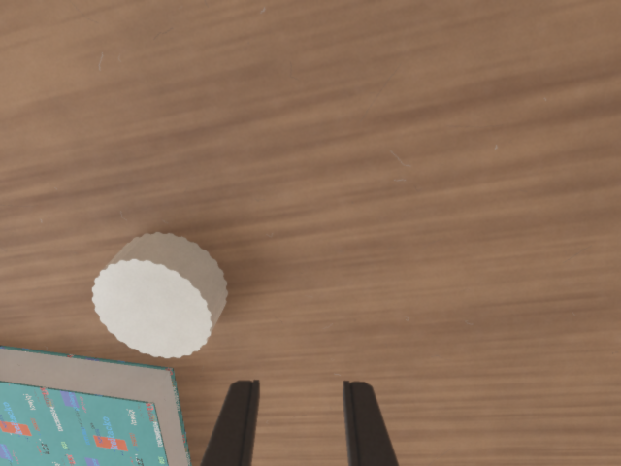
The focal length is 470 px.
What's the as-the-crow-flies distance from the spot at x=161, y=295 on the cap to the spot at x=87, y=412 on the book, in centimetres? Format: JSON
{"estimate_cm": 9.7}
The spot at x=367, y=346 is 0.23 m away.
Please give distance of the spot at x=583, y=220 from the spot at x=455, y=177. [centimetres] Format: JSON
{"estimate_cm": 5.2}
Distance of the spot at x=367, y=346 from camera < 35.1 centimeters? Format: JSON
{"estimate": true}
